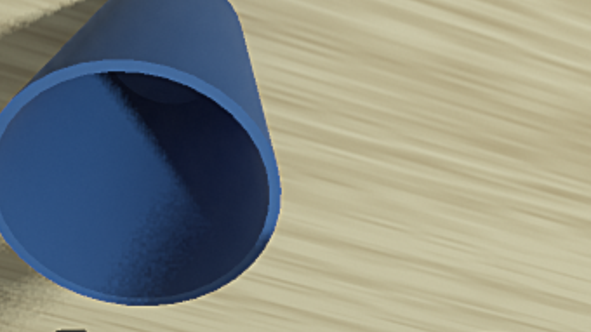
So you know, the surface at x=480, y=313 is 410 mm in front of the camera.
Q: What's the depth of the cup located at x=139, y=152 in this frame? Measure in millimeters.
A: 297
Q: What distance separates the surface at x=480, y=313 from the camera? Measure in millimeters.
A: 410
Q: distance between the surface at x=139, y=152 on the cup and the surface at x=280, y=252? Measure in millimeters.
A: 113
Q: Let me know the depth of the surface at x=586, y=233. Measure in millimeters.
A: 382
